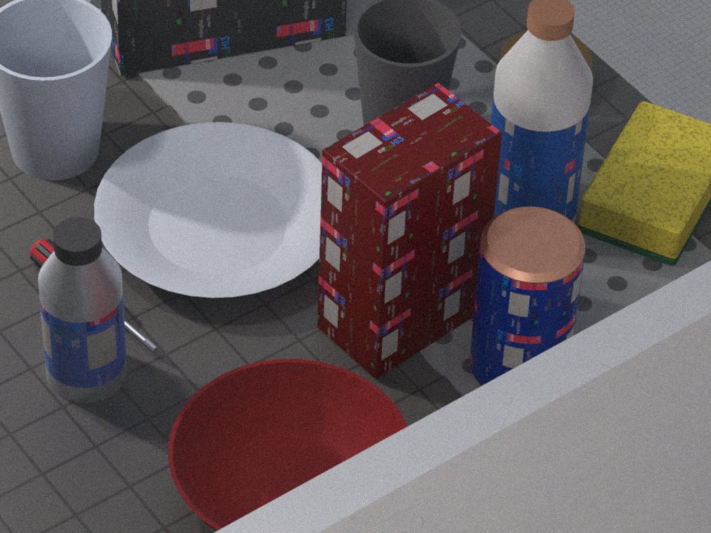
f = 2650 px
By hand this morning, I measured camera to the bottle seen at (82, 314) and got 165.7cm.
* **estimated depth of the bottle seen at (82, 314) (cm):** 165.7
